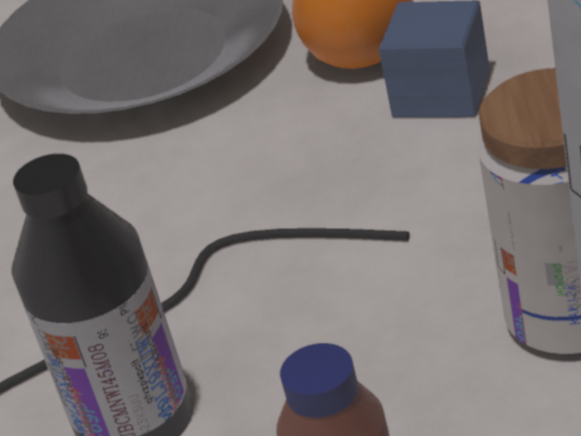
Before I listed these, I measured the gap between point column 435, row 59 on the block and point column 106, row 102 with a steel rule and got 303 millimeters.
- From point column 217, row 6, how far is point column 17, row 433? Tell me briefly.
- Straight line: 525 millimeters.
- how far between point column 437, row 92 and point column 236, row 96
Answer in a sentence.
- It comes to 188 millimeters.
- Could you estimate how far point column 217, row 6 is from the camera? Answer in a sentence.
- It's 1492 millimeters away.
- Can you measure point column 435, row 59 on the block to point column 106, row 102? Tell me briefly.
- 303 millimeters
